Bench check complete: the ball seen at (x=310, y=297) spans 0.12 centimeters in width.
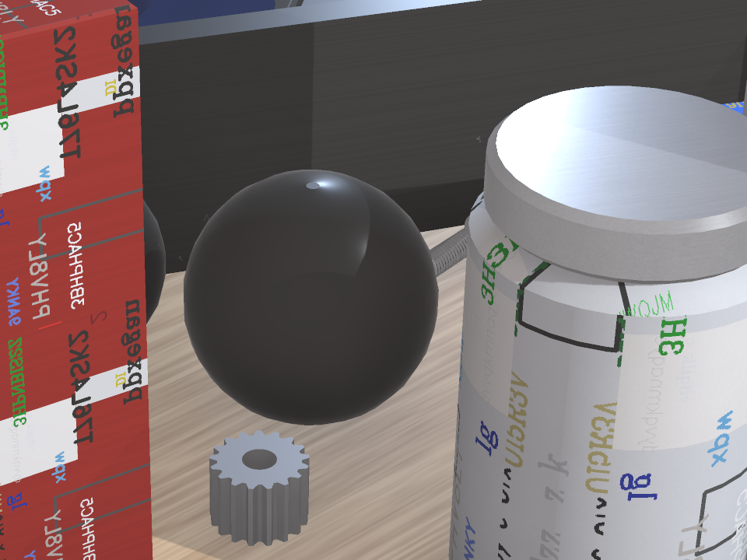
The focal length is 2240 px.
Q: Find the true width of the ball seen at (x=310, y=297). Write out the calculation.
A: 0.12 centimeters can't be right, so I'll go by the picture.
Distance from the camera ≈ 57.6 cm
Endpoints: (184, 297), (437, 297)
Size in the image = 437 - 184 = 253 px
Actual size = distance from the camera · size in the image / focal length = 57.6 · 253 / 2240 = 6.5 cm
